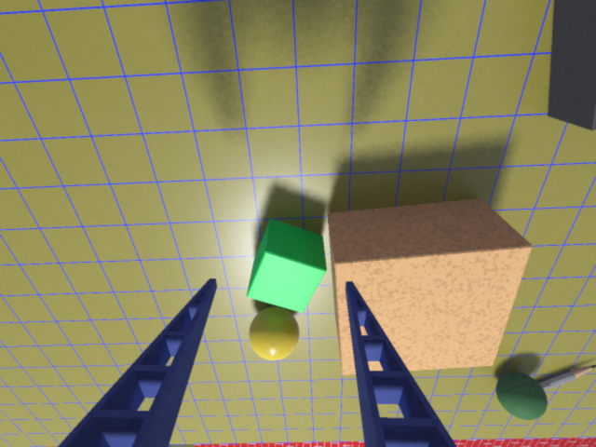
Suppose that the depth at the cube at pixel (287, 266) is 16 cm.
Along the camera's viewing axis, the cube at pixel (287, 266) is 16 cm out.
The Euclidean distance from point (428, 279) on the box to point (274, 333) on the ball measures 9.9 cm.
